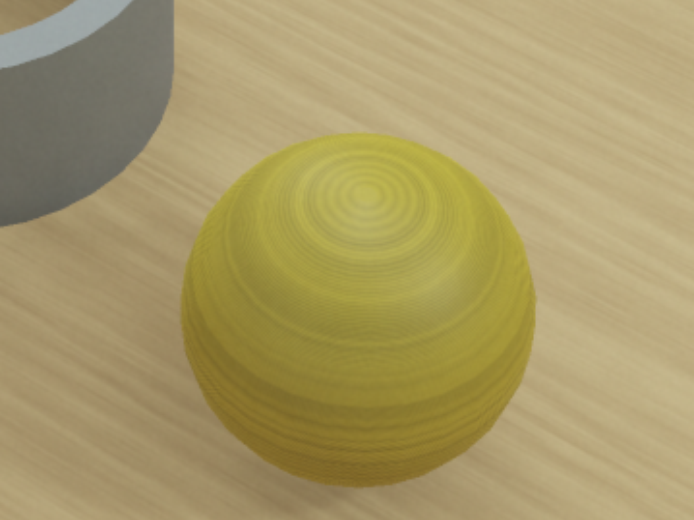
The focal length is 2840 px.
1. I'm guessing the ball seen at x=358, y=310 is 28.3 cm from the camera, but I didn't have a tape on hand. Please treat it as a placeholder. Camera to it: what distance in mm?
The camera sees the ball seen at x=358, y=310 at a depth of 503mm.
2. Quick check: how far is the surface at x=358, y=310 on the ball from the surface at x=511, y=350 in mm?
From the surface at x=358, y=310 on the ball to the surface at x=511, y=350 it is 33mm.
